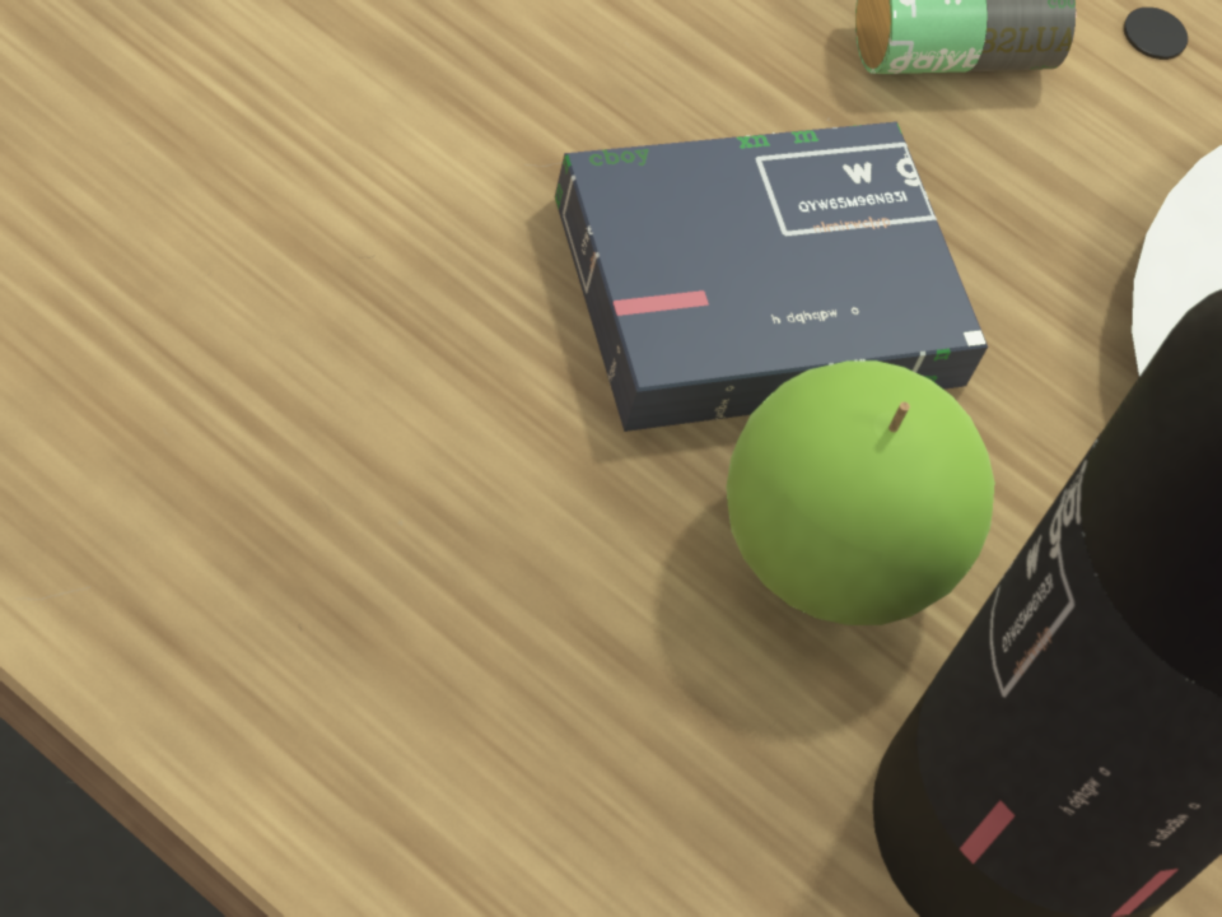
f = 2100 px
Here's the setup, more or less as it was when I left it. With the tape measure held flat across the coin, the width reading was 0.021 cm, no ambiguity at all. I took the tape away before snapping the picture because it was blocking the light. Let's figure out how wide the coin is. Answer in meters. That 0.021 cm doesn't fit this picture. I'd estimate 0.021 m.
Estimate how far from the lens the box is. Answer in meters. 0.589 m
